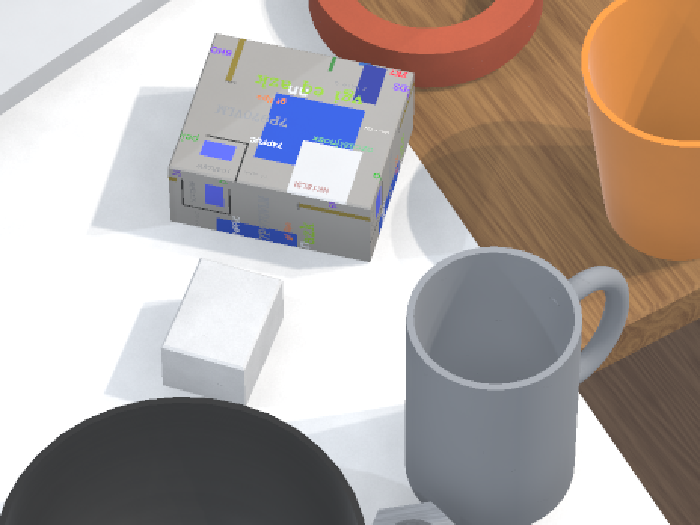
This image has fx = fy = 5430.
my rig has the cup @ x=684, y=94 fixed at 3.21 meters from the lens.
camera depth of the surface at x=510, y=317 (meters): 3.07
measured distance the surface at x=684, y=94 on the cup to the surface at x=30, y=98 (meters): 0.39
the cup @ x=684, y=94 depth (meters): 3.21
